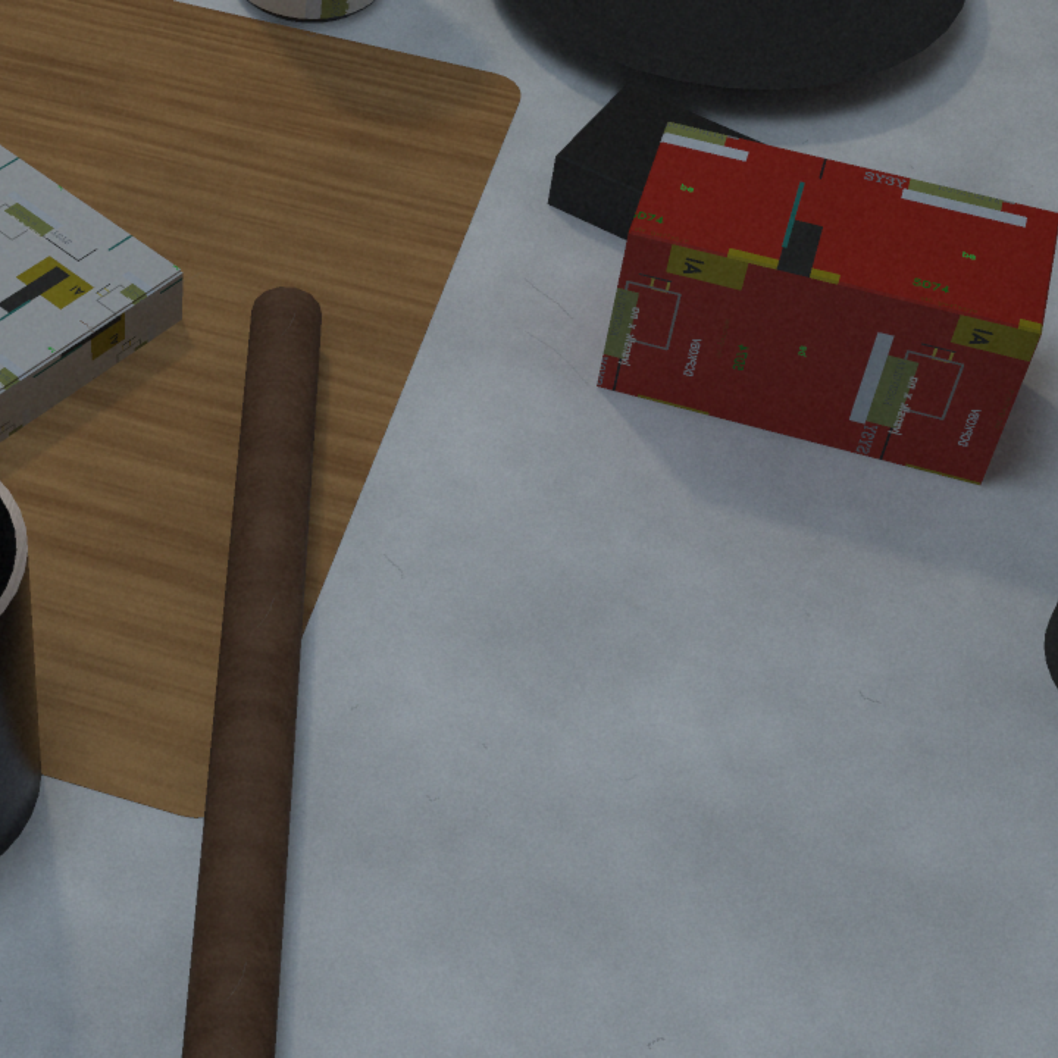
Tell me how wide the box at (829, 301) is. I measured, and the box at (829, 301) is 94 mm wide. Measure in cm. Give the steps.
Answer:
True size ~ 9.4 cm, as given
No estimate is needed, so the answer is 9.4 cm.
